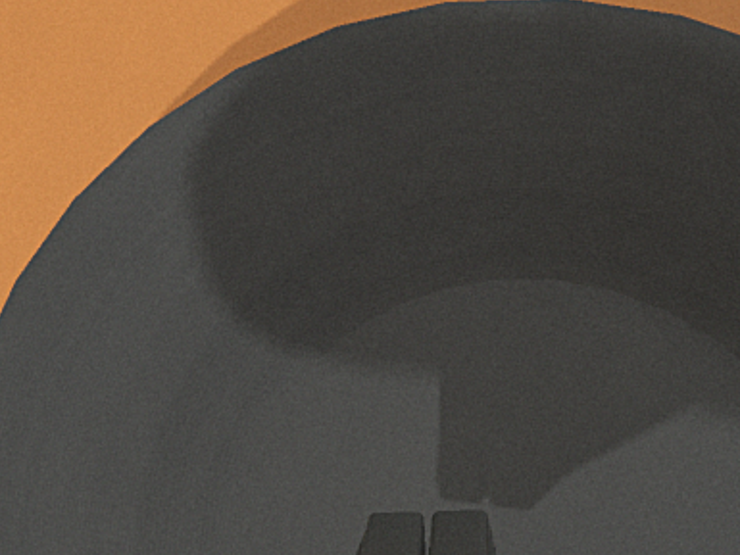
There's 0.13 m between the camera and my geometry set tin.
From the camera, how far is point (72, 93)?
0.177 m

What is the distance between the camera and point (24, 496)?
0.164 m

